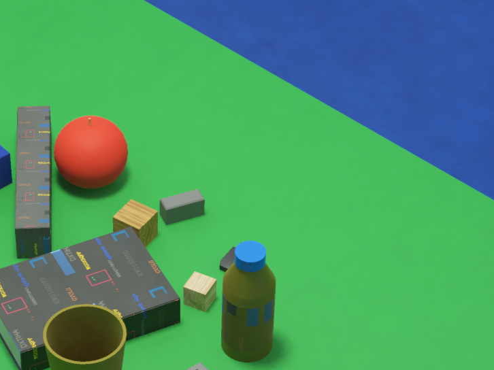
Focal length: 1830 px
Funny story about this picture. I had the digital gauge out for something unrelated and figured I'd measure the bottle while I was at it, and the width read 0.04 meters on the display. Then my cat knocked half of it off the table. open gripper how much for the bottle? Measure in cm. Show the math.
Real size = 4.0 cm (your figure)
No estimate is needed, so the answer is 4.0 cm.
